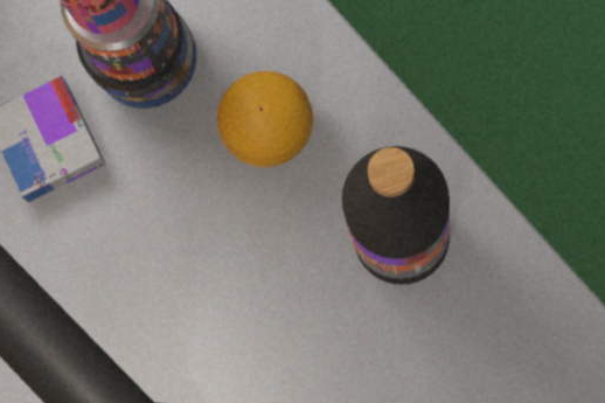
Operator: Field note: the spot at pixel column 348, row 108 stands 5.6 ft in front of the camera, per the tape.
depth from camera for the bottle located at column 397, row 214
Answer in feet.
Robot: 4.8 ft
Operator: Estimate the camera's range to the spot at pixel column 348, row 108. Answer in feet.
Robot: 5.6 ft
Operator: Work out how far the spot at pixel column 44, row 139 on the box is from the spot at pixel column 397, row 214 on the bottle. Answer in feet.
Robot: 1.2 ft
